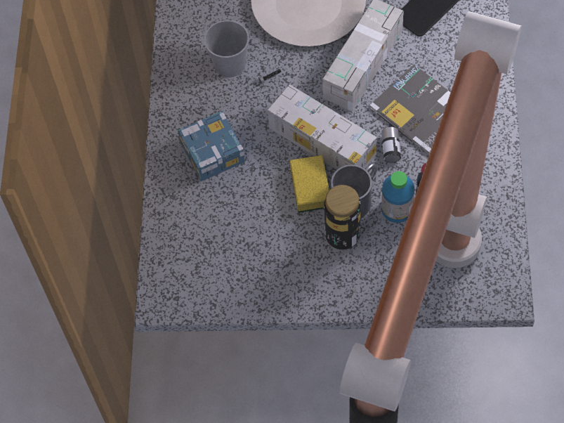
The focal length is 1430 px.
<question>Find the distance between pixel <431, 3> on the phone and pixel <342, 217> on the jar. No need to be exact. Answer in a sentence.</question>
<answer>A string stretched from pixel <431, 3> on the phone to pixel <342, 217> on the jar would measure 0.6 m.</answer>
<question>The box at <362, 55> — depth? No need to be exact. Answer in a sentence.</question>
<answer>Seen from the camera, the box at <362, 55> lies at a depth of 2.8 m.</answer>
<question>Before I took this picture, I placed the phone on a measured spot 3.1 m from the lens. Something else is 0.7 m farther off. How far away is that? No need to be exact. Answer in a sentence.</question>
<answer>That comes to 3.8 m.</answer>
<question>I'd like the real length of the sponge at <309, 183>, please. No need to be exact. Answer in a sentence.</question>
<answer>The longest visible dimension of the sponge at <309, 183> is 0.1 m.</answer>
